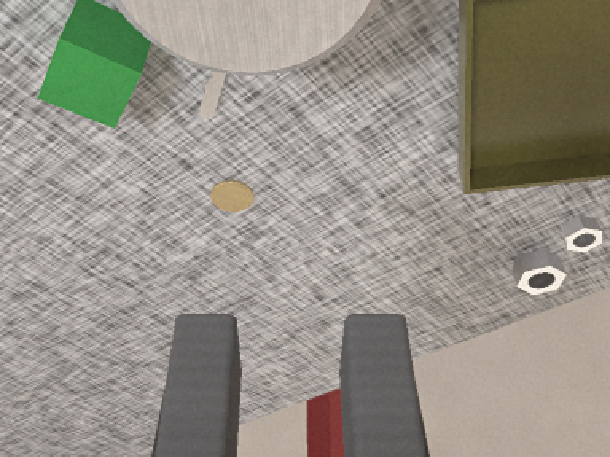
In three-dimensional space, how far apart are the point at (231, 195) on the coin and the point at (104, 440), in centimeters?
35.2 centimetres
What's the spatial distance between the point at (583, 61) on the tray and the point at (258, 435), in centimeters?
238.5 centimetres
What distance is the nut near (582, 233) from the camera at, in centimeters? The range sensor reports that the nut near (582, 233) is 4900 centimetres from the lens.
It looks closer to 37.9 centimetres, so I'd double-check that 4900 centimetres.
